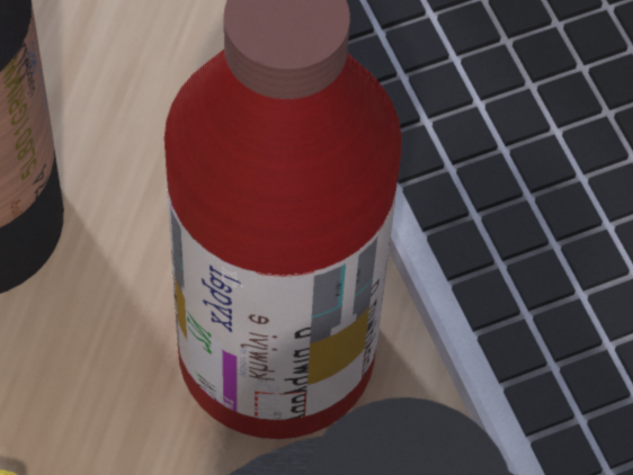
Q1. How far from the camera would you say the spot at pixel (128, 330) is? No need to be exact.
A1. 65 cm

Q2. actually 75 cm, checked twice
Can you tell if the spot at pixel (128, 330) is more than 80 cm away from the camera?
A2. No

